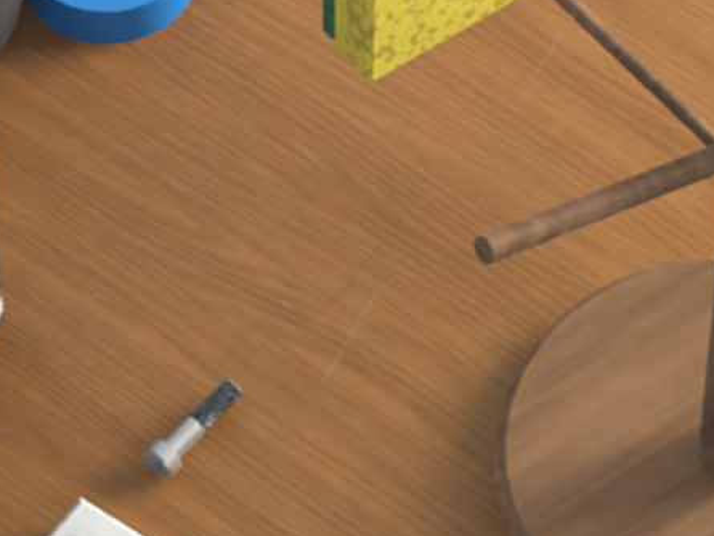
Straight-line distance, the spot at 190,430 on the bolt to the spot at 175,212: 9 cm.
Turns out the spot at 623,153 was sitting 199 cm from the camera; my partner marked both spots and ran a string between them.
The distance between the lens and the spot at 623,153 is 199 cm.
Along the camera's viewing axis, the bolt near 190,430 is 192 cm out.
